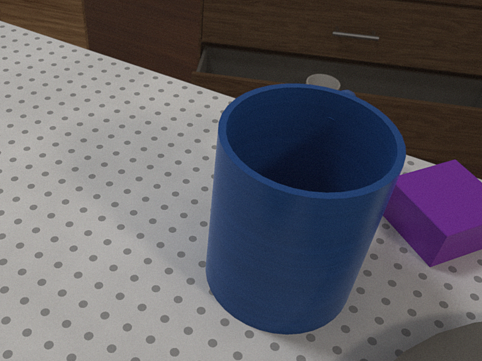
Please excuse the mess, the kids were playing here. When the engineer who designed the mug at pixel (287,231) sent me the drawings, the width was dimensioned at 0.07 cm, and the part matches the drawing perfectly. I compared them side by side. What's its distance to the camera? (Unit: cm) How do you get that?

0.07 cm can't be right, so I'll go by the picture.
Actual span ≈ 6.5 cm
Edges: (211, 201), (382, 217)
Span in pixels = sqrt((382 - 211)^2 + (217 - 201)^2) = 172 px
Focal length ≈ 530 px
Distance from the camera = focal length * actual span / span in pixels = 530 * 6.5 / 172 = 20.0 cm
